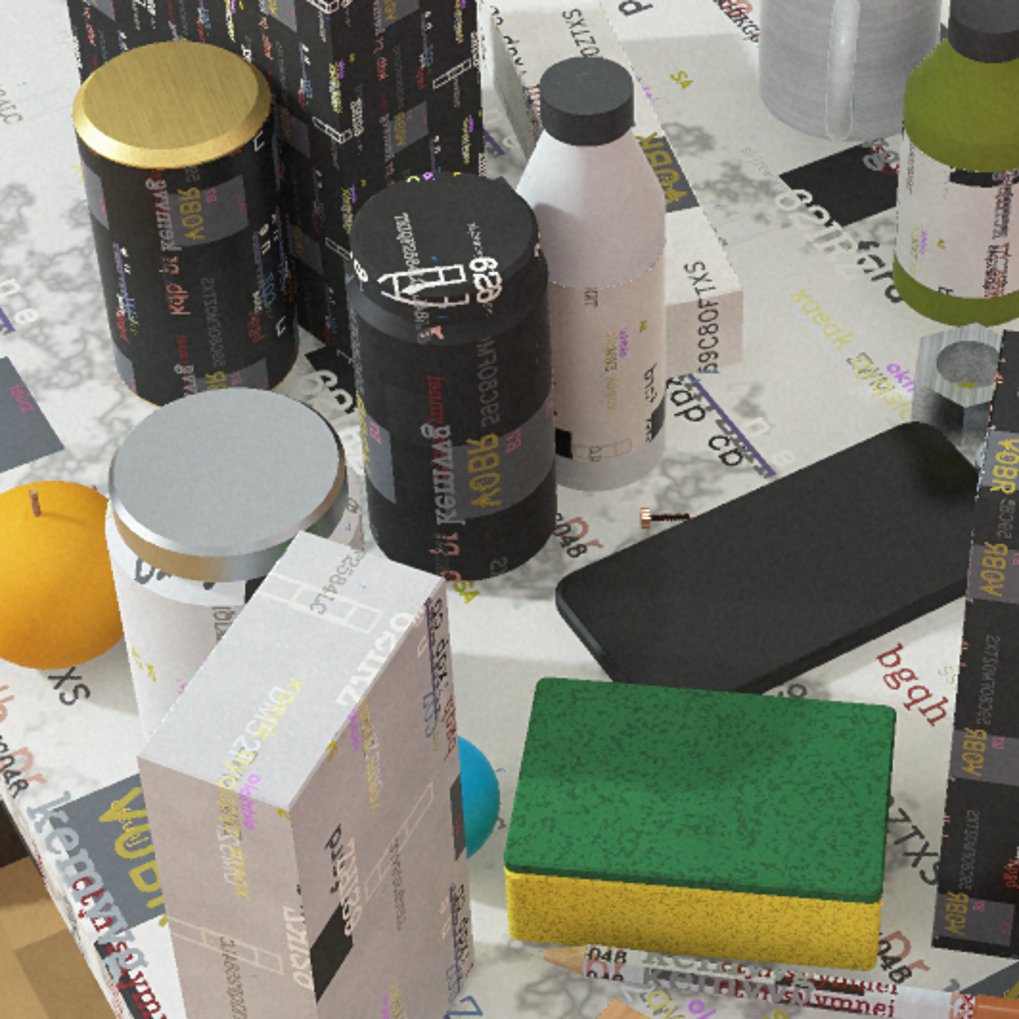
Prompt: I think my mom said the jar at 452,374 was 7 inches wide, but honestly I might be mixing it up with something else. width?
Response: The jar at 452,374: about 2.5 inches.

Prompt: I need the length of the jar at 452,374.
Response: About 5.6 inches, I think.

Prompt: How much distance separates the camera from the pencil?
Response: It's 36 inches away.

